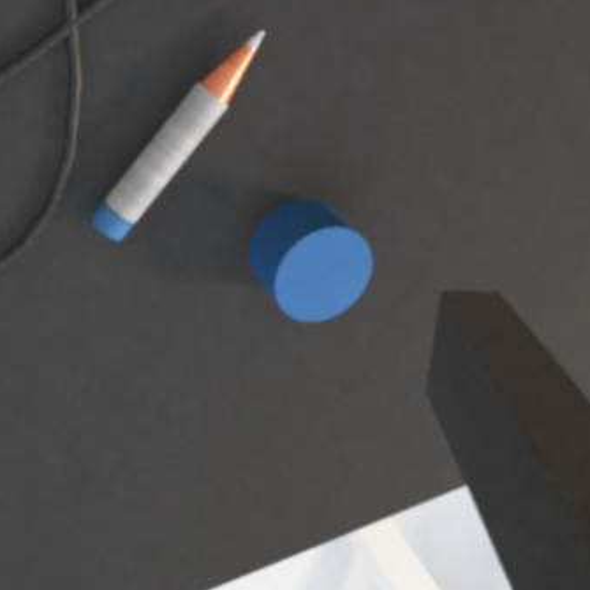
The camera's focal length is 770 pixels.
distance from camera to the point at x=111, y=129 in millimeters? 286 millimeters
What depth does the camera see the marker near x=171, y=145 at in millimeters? 285 millimeters
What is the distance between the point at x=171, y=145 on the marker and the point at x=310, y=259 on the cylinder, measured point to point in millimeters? 77 millimeters
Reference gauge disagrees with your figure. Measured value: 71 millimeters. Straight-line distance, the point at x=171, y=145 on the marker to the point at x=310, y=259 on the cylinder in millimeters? 71 millimeters
